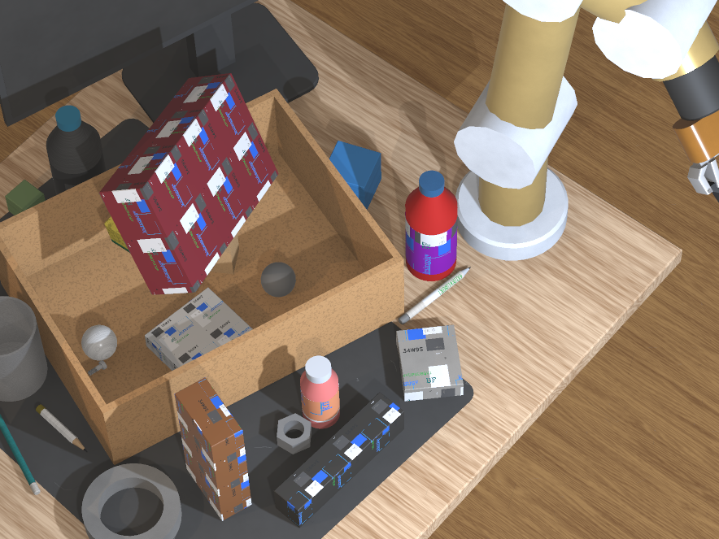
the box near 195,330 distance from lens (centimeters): 290
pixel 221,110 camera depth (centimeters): 286
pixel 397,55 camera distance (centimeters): 430
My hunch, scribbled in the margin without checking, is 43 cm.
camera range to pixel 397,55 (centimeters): 430
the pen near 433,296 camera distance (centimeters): 294
